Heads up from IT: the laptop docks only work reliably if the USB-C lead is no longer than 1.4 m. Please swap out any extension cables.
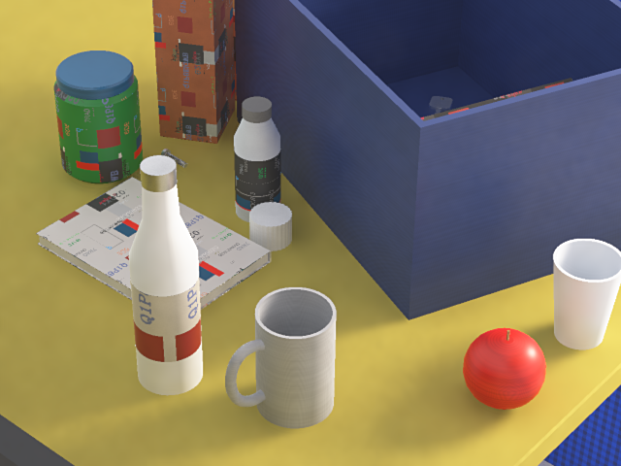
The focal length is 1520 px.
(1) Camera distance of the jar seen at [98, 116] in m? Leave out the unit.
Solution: 1.59
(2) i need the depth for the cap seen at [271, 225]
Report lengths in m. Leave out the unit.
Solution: 1.54
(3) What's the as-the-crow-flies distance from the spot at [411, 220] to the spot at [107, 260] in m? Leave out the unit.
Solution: 0.32
